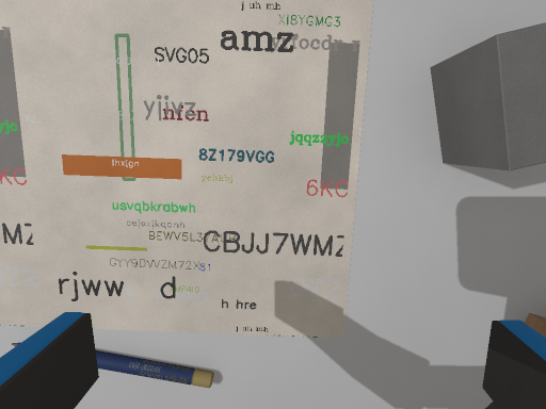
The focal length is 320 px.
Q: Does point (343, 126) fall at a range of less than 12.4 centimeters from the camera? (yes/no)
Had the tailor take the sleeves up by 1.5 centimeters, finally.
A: no
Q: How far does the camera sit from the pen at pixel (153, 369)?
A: 17.7 centimeters
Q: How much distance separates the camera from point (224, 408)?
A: 19 centimeters
